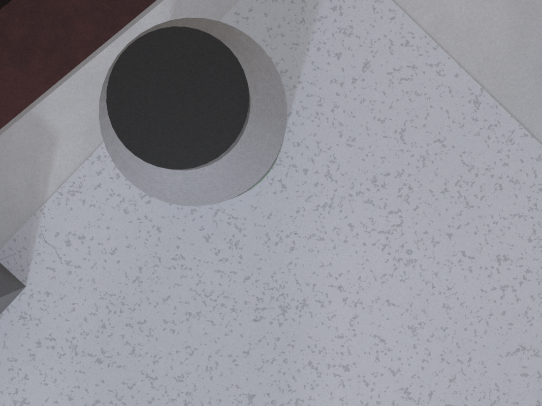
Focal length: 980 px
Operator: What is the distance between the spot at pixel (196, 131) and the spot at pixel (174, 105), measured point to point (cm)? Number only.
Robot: 0.7
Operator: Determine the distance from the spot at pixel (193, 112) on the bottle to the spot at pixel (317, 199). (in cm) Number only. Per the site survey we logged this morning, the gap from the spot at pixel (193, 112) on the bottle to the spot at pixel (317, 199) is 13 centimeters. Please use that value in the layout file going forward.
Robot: 13
